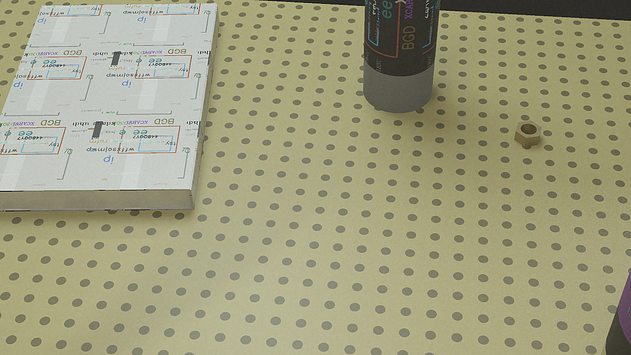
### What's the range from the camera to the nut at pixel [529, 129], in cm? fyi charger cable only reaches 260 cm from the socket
75.3 centimetres

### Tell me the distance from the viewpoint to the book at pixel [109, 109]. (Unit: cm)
75.4 centimetres

